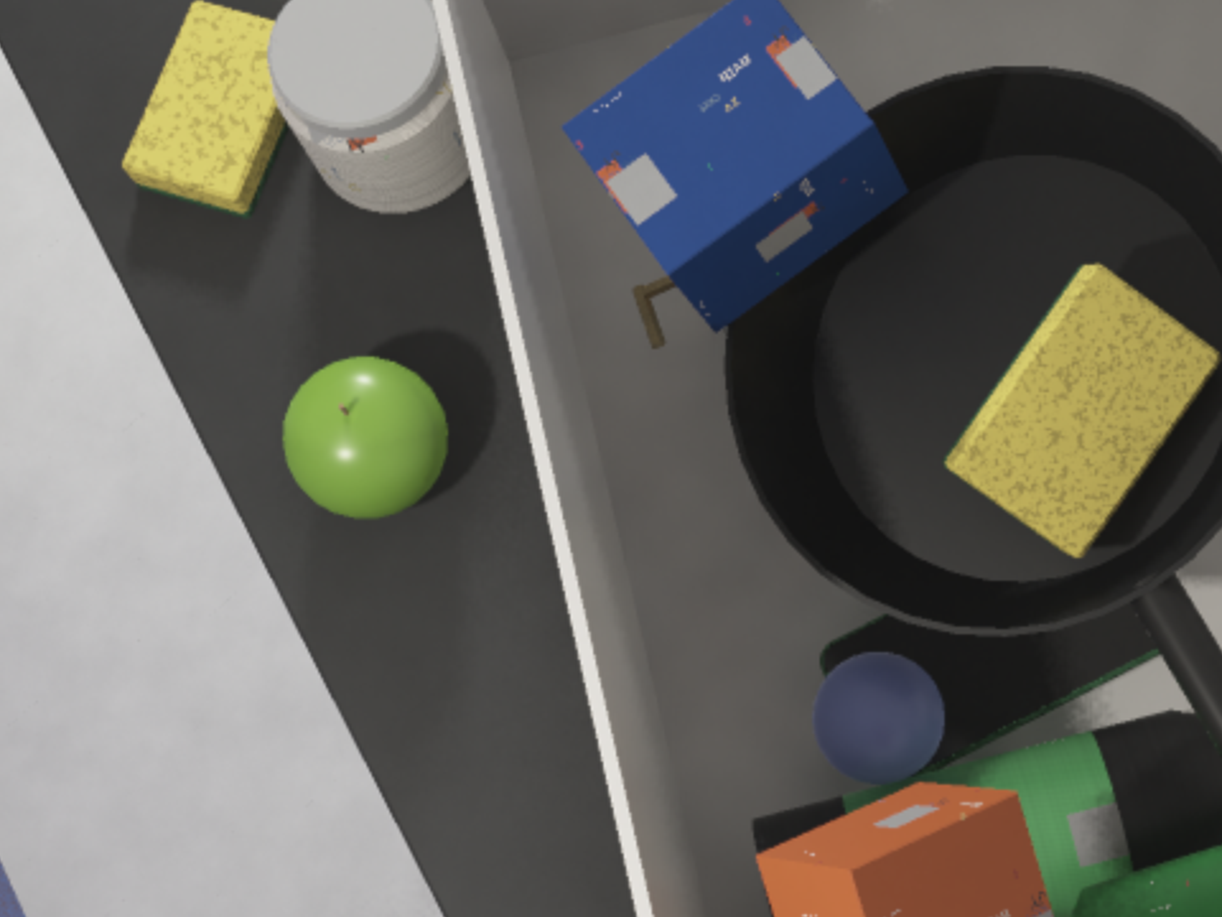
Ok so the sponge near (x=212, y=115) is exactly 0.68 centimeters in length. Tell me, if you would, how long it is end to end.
I think there's been a mix-up: it looks like 9.9 centimeters, not 0.68 centimeters.
